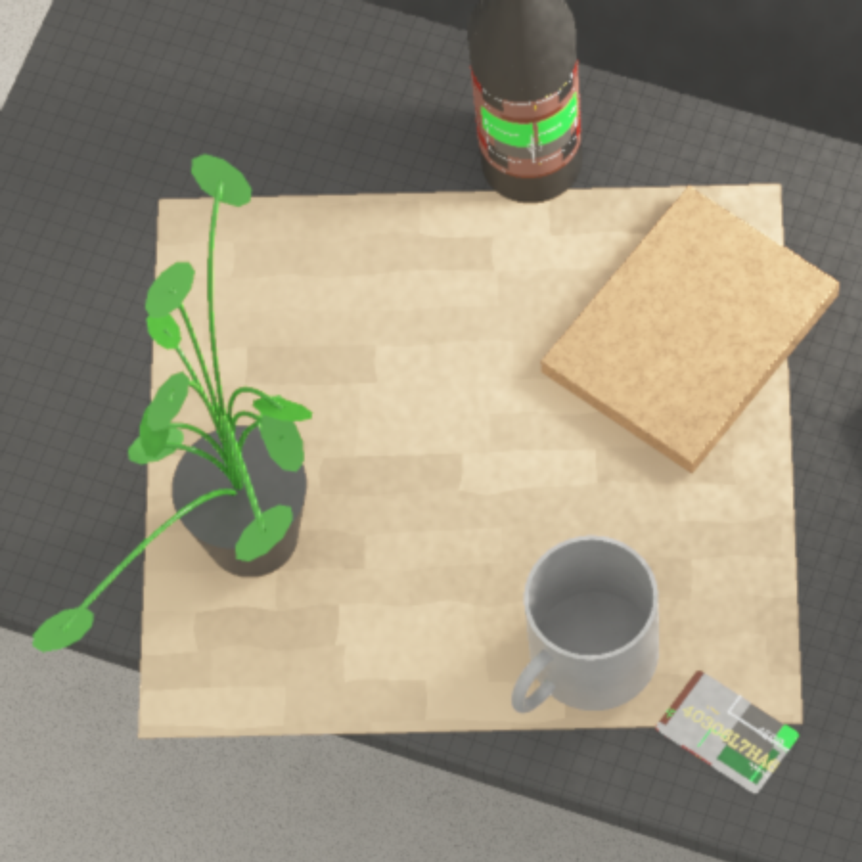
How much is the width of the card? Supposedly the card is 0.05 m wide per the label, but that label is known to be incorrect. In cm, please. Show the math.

Distance ≈ 257.6 cm
Opposite edges: (707, 761), (746, 701)
Apparent size = √((746 - 707)² + (761 - 701)²) = 72 px
Focal length ≈ 3700 px
True size = distance · apparent size / focal length = 257.6 · 72 / 3700 = 5.0 cm
